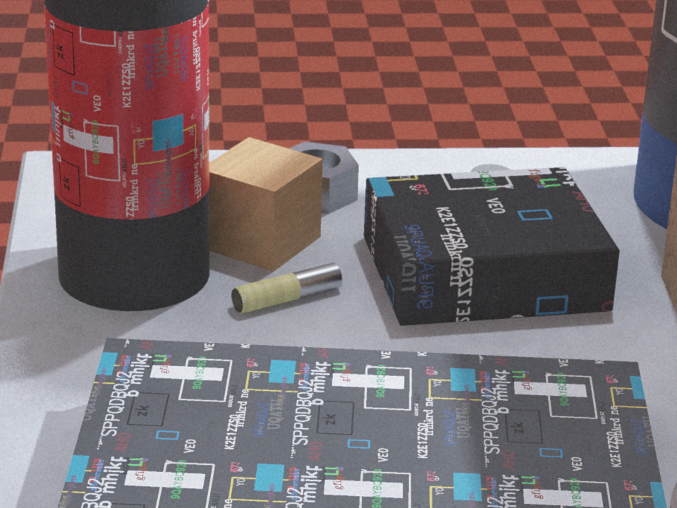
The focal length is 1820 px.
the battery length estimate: 4.5 cm.
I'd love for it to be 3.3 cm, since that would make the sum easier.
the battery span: 4.5 cm.
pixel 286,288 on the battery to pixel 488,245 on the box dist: 7.9 cm.
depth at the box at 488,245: 69.5 cm.
